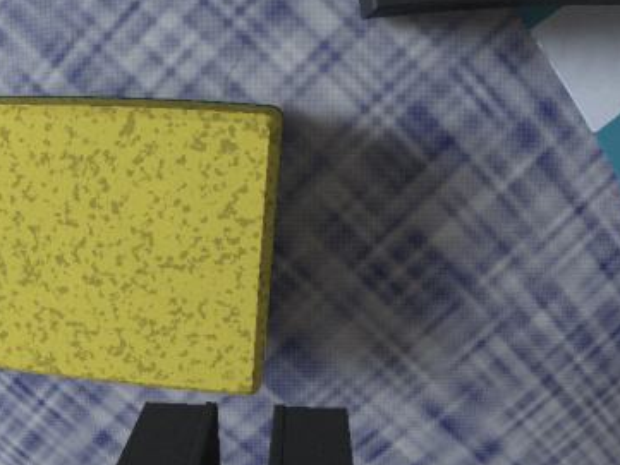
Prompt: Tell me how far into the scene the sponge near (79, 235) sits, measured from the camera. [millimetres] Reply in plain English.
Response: About 127 mm from the camera.

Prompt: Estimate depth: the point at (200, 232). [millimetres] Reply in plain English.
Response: It's roughly 127 mm from the lens.

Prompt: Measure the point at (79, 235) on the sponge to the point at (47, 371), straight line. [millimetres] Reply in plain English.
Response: roughly 35 mm

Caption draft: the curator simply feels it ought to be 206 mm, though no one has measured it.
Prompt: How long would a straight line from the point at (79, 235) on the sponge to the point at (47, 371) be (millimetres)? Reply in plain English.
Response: My estimate is 35 mm.

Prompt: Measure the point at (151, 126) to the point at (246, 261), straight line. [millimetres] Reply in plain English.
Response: It's about 34 mm.

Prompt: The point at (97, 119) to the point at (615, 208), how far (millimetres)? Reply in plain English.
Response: Approximately 135 mm.

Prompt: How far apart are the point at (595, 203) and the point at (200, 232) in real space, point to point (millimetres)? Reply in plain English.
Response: That's roughly 106 mm.

